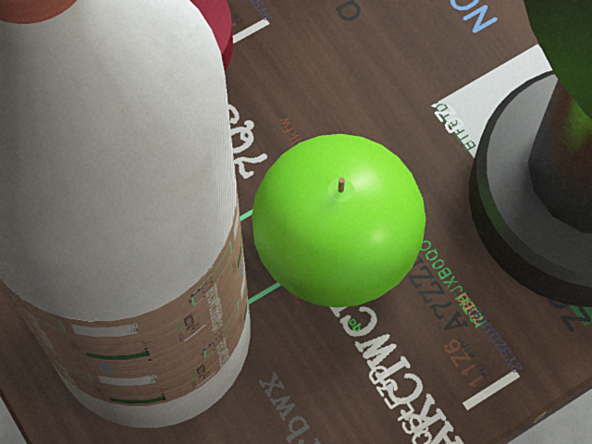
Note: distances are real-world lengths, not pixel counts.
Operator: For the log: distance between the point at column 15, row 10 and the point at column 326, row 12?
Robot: Approximately 35.8 centimeters.
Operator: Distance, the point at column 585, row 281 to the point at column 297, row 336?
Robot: It comes to 12.7 centimeters.
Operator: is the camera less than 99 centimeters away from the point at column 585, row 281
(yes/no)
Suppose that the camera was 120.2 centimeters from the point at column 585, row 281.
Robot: no
